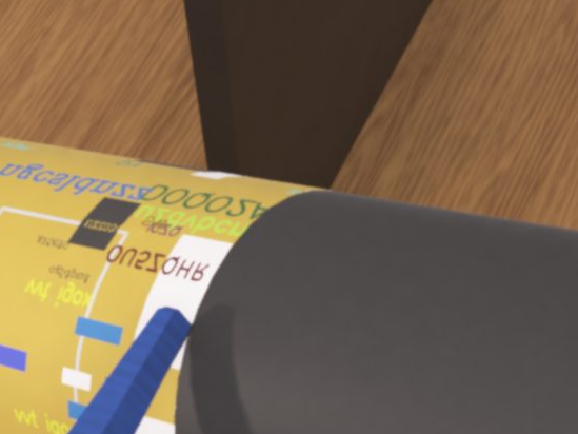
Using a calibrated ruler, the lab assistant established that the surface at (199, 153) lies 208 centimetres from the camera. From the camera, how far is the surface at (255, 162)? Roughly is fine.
The camera is 167 centimetres from the surface at (255, 162).
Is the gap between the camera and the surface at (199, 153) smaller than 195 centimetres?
No.
